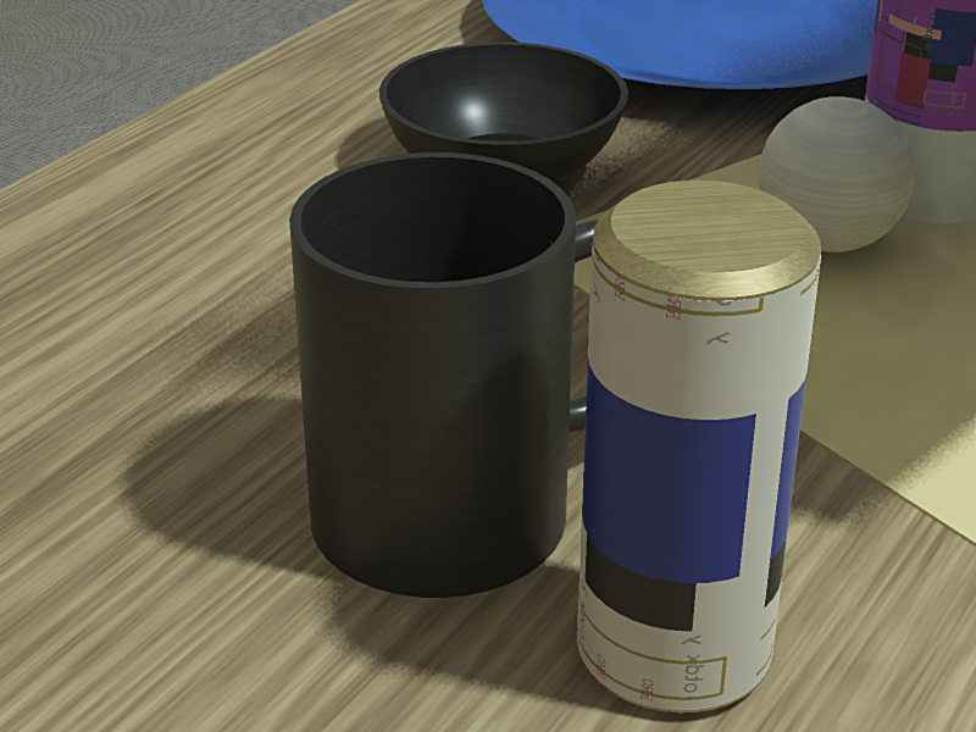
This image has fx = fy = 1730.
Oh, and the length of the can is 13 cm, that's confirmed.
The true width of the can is 5 cm.
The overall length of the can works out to 13 cm.
